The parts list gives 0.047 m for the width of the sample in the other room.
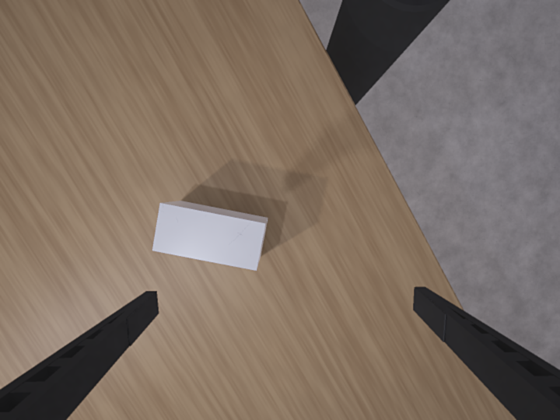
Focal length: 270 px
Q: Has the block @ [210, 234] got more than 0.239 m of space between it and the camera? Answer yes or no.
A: no
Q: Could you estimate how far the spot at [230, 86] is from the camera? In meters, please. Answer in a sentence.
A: Relative to the camera, the spot at [230, 86] sits at a depth of 0.239 m.
